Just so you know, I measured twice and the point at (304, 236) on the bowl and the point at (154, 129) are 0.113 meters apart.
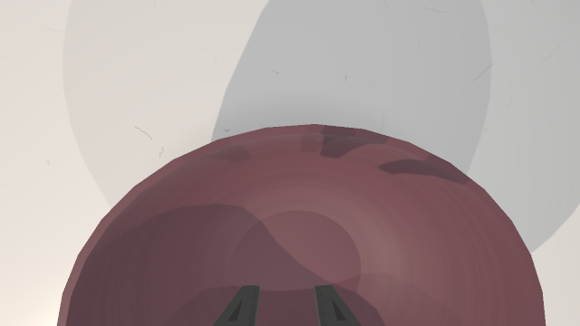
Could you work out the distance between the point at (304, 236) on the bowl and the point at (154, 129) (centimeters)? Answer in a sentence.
Measured point to point, the point at (304, 236) on the bowl and the point at (154, 129) are 11.3 cm apart.
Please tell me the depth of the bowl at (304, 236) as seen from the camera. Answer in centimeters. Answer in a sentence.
In camera coordinates, the bowl at (304, 236) has a depth of 22.7 cm.
